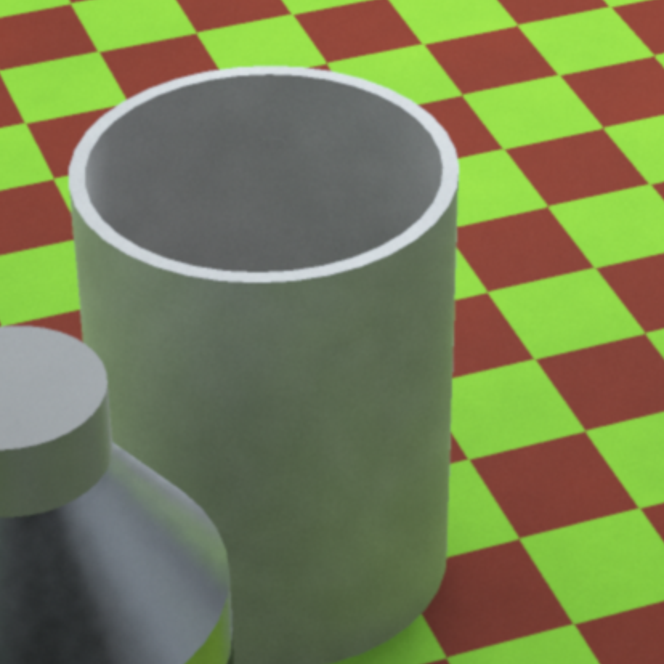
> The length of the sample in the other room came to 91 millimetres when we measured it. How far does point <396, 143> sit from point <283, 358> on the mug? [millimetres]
63 millimetres.
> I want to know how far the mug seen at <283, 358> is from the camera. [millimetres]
462 millimetres.
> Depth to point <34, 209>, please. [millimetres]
644 millimetres.
